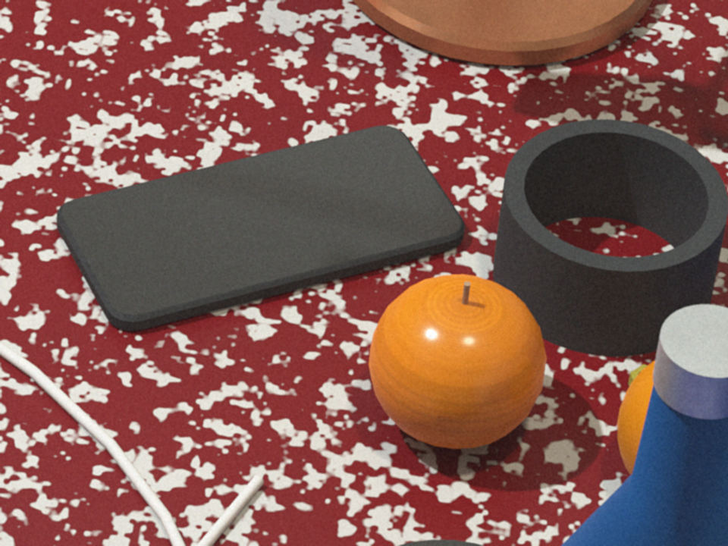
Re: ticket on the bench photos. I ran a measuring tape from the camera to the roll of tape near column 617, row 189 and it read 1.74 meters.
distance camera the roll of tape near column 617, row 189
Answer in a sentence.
The camera sees the roll of tape near column 617, row 189 at a depth of 1.74 meters.
